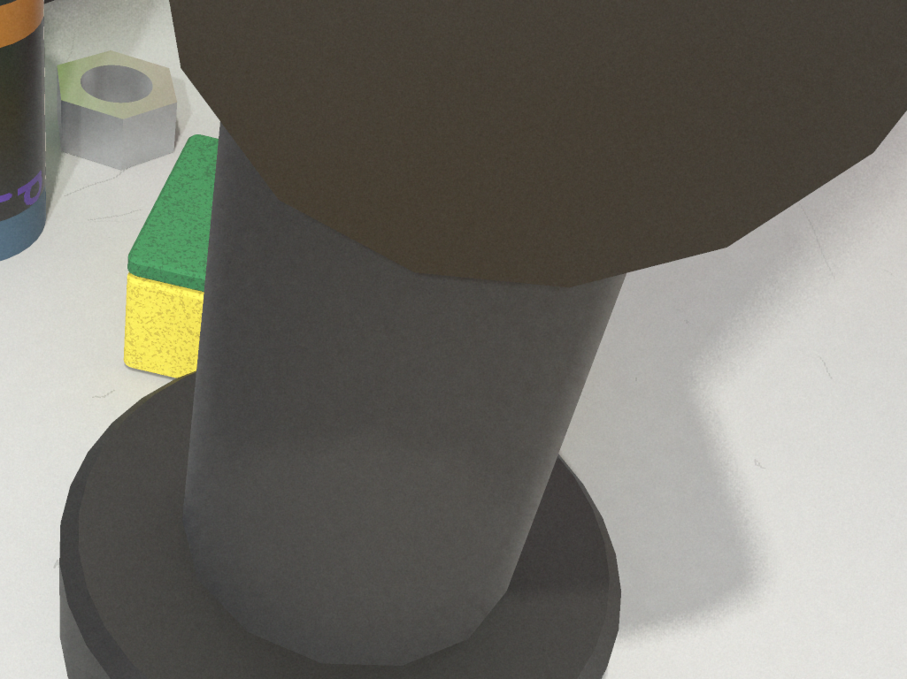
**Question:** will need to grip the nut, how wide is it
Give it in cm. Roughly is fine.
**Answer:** 4

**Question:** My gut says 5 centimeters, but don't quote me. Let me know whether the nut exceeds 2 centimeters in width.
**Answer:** yes

